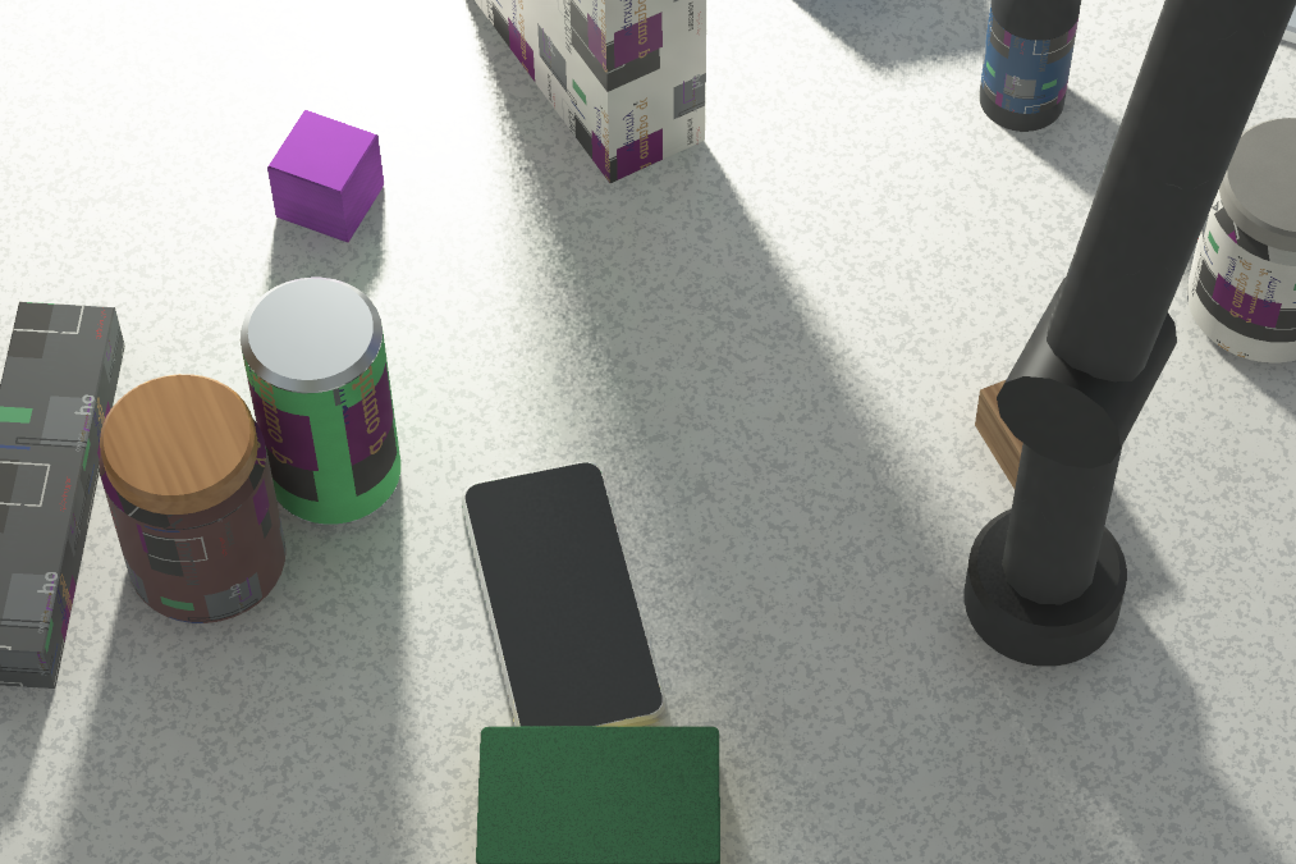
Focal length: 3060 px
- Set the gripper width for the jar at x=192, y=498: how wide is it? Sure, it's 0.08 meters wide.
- The answer is 0.08 meters.
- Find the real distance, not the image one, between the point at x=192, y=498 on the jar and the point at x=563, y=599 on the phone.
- Straight line: 0.21 meters.
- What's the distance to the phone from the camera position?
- The camera is 1.6 meters from the phone.
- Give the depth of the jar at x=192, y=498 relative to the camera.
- The camera is 1.49 meters from the jar at x=192, y=498.
